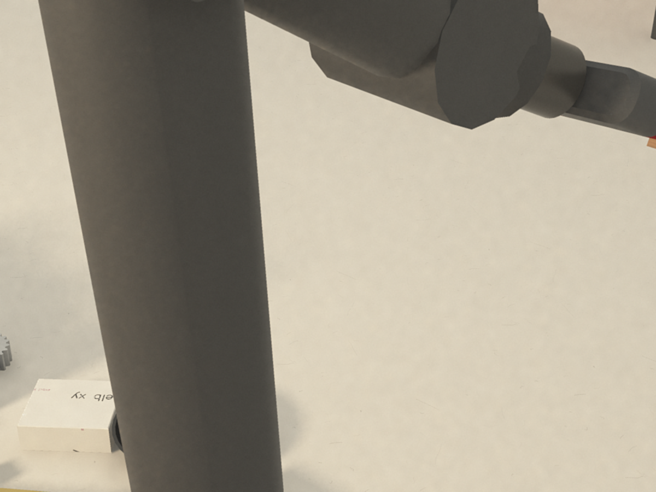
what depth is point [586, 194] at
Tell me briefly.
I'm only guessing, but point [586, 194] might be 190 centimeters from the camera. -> 138.5 centimeters.
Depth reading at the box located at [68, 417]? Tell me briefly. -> Looks like 92.8 centimeters.
